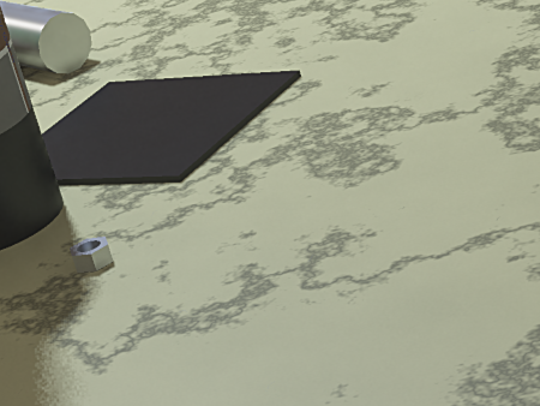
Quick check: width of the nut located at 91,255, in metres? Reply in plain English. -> Edge to edge, the nut located at 91,255 spans 0.013 meters.
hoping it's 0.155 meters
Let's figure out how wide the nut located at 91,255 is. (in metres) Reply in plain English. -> The true width of the nut located at 91,255 is 0.013 meters.
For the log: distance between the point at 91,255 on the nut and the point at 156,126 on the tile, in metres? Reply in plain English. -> The 3D distance between the point at 91,255 on the nut and the point at 156,126 on the tile comes to 0.122 meters.
